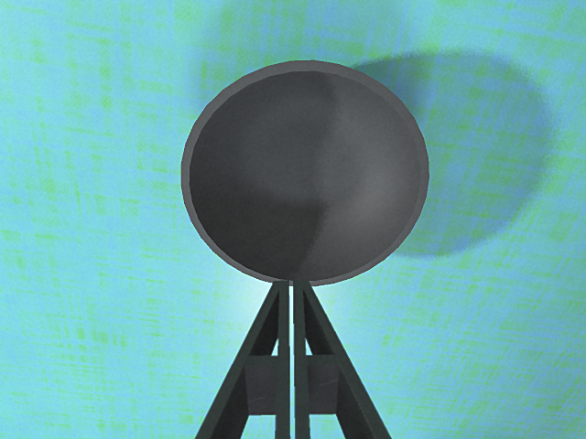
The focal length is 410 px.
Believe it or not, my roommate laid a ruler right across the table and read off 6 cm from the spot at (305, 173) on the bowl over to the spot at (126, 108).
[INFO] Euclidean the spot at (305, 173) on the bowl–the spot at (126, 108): 6 cm
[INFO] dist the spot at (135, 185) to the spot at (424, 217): 10 cm
